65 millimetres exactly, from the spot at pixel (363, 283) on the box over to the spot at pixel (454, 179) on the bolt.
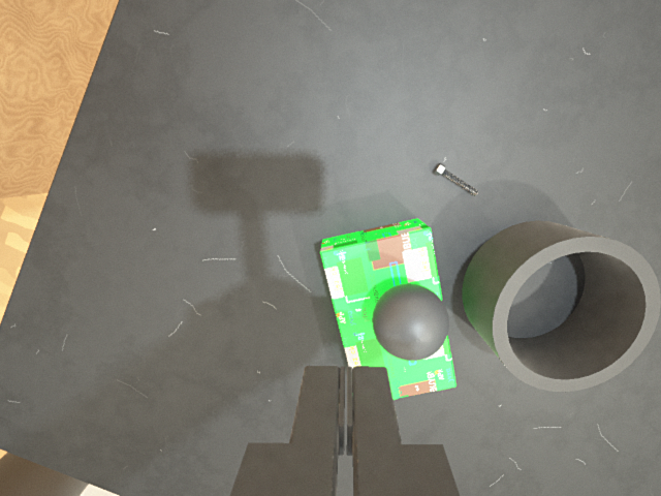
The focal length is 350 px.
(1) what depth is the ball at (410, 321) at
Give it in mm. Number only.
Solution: 123
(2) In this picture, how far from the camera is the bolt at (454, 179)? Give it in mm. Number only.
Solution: 159
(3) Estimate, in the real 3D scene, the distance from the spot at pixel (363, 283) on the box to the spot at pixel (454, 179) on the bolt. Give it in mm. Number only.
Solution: 65
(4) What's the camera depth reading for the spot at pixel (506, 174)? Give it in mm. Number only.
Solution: 161
